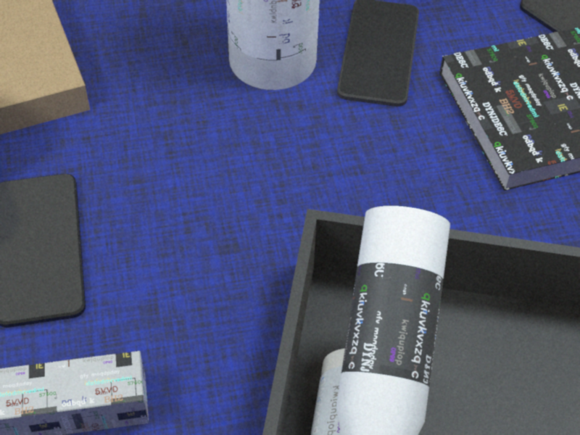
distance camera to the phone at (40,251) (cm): 86.3
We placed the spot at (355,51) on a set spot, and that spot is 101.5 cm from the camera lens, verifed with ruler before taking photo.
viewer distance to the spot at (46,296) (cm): 83.6
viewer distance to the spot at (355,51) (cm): 101.5
